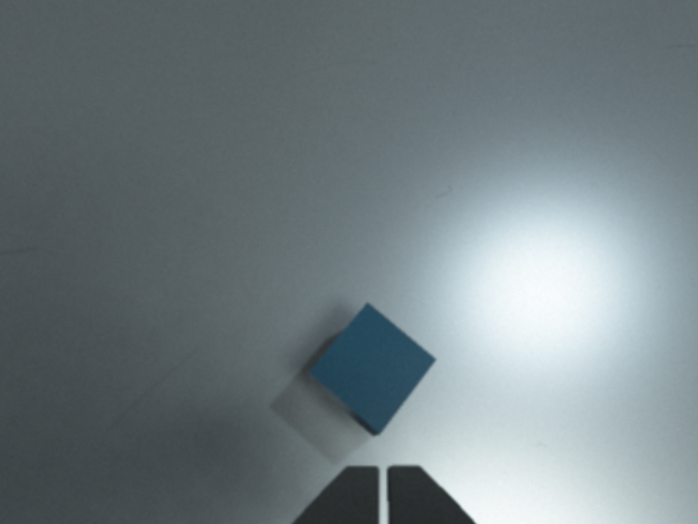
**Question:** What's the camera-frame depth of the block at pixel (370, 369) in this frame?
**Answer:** Around 19.4 cm.

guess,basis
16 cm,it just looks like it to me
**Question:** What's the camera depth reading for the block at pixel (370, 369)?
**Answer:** Roughly 19.4 cm.

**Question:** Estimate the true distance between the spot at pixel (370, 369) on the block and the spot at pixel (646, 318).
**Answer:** Around 10.7 cm.

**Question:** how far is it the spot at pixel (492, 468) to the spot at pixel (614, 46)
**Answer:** 17.8 cm

